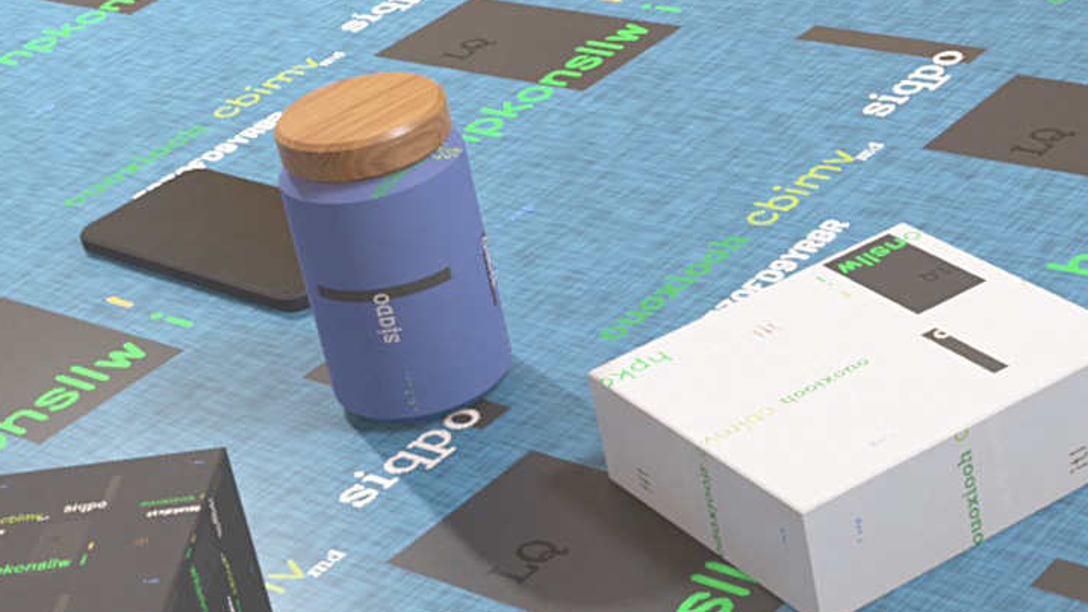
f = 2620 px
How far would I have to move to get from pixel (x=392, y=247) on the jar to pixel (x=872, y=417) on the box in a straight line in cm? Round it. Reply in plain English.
Straight-line distance, pixel (x=392, y=247) on the jar to pixel (x=872, y=417) on the box: 19 cm.

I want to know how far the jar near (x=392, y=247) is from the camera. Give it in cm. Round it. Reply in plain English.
The depth of the jar near (x=392, y=247) is 88 cm.

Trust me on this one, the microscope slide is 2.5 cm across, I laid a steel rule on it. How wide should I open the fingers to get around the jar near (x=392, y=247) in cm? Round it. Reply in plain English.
The physical width of the jar near (x=392, y=247) comes out to 6 cm.

